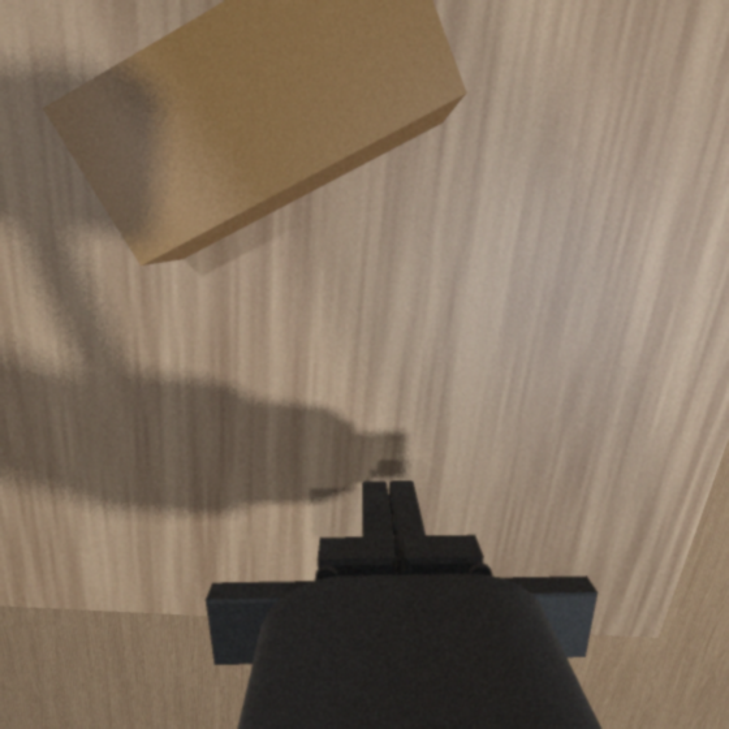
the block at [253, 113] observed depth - 10.9 cm
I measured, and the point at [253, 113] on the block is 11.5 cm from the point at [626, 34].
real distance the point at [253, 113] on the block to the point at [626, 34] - 11.5 cm
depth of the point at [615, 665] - 102.9 cm
